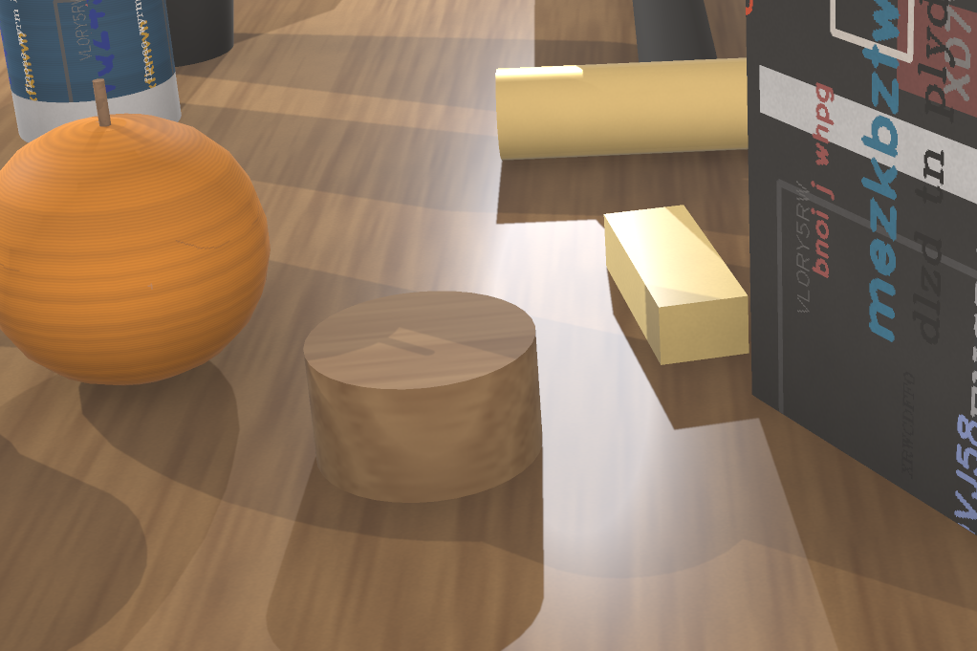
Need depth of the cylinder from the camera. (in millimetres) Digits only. 365
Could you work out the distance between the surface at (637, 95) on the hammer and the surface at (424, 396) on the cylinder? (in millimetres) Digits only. 198
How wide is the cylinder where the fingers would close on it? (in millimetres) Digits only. 46
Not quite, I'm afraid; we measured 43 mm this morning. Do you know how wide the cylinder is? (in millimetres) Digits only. 43
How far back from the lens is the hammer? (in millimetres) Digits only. 514
